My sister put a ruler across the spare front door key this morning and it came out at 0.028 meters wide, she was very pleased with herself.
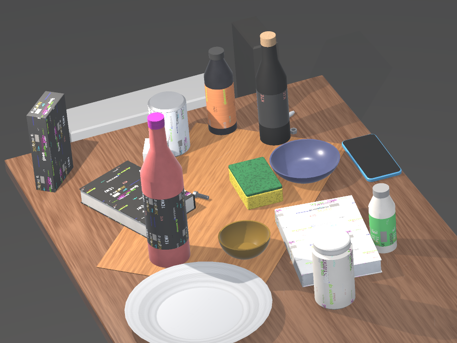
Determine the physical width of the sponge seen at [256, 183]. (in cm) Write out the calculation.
Depth: about 491.1 cm
Opposite edges: (234, 188), (276, 177)
Size in the image = sqrt((276 - 234)^2 + (188 - 177)^2) = 43 px
Focal length: about 2610 px
Real size = depth * size in the image / focal length = 491.1 * 43 / 2610 = 8.1 cm
